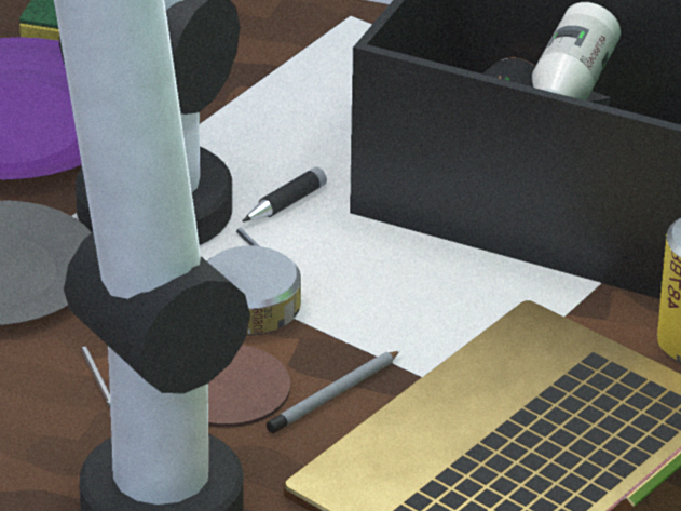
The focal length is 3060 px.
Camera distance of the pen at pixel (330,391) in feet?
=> About 8 feet
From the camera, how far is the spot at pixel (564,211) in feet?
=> About 8.4 feet
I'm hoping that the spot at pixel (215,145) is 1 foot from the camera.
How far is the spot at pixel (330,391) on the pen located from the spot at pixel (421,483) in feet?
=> About 0.4 feet
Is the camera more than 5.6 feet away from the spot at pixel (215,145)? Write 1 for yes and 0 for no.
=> 1
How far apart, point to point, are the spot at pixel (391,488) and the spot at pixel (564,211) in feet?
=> About 1.1 feet
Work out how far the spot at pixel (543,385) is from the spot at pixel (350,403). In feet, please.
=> About 0.5 feet
